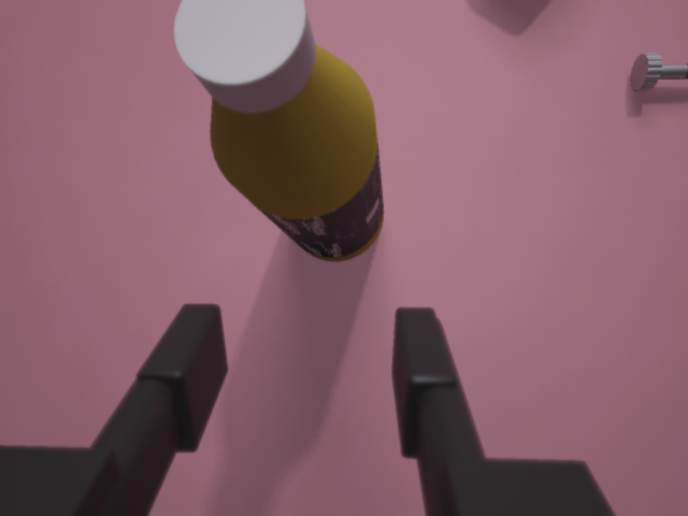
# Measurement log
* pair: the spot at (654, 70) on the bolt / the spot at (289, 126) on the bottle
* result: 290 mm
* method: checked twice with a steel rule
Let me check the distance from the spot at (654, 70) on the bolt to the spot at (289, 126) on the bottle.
290 mm
